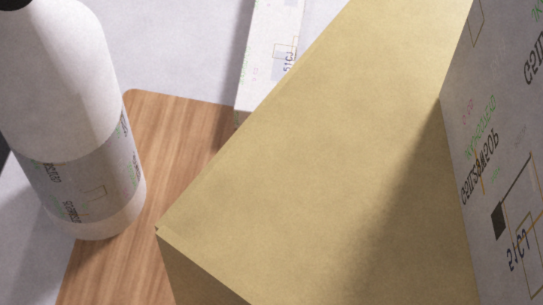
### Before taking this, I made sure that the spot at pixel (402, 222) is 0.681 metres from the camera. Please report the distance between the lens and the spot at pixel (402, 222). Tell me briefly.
0.681 metres, going by the figure you gave.

